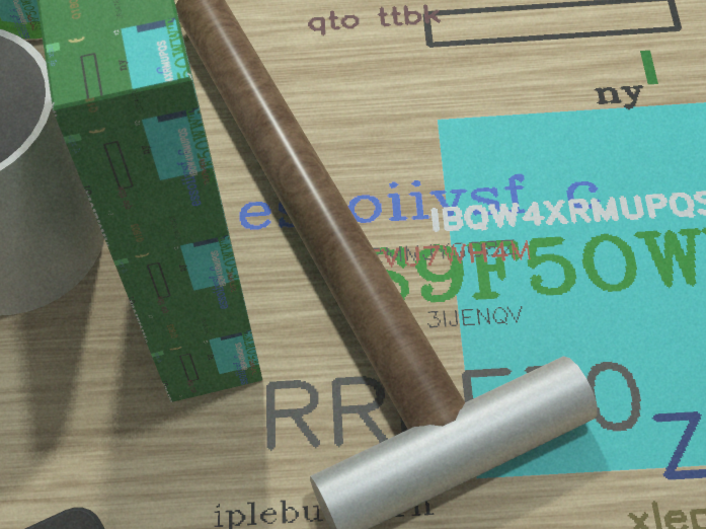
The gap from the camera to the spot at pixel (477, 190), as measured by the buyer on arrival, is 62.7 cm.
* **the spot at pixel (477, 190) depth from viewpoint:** 62.7 cm
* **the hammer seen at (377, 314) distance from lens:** 55.5 cm
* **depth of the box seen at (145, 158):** 40.9 cm
